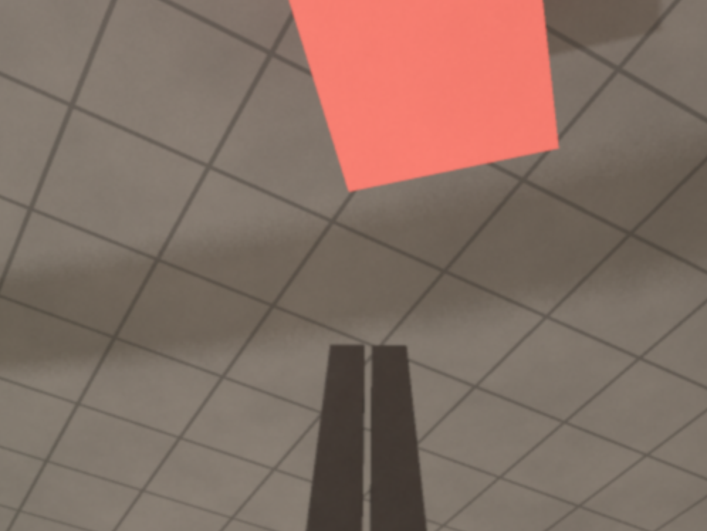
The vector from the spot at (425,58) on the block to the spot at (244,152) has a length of 10.8 cm.
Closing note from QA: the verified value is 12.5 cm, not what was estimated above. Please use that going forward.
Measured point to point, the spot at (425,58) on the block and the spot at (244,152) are 12.5 cm apart.
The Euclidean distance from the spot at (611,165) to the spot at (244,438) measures 24.4 cm.
